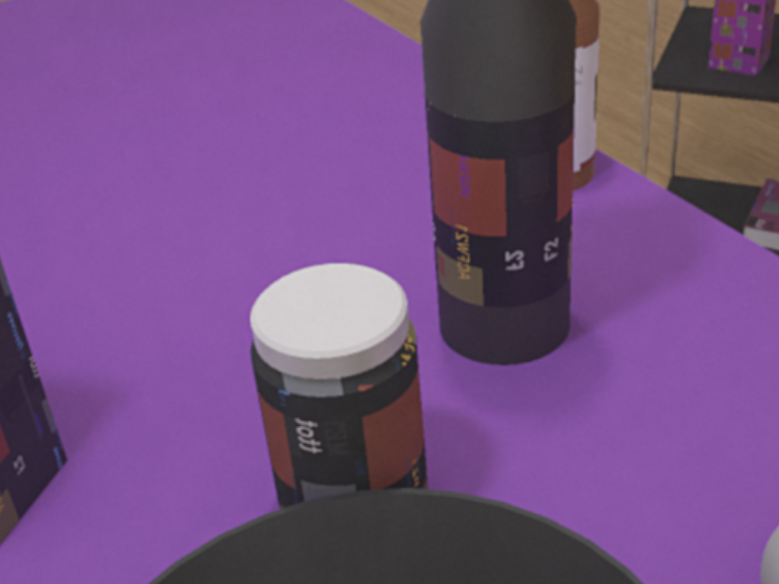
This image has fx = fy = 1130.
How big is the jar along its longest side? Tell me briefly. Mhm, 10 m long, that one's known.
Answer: I think there's been a mix-up: it looks like 10 cm, not 10 m.
